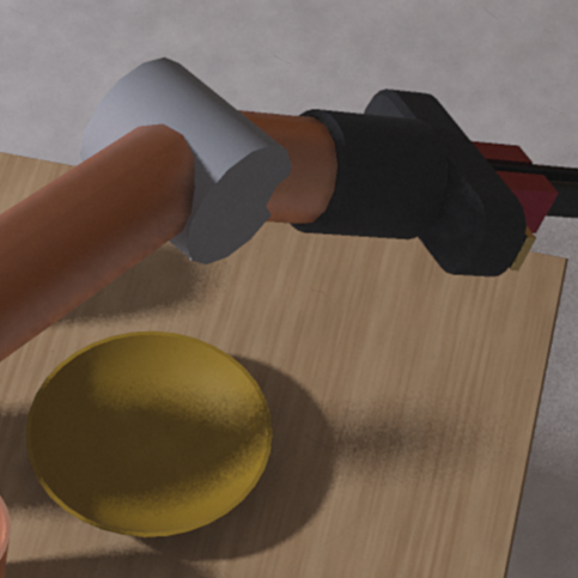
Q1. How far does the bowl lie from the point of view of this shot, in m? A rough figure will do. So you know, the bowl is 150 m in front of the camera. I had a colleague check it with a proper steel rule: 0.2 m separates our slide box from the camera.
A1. That 150 m doesn't fit this picture. I'd estimate 1.7 m.

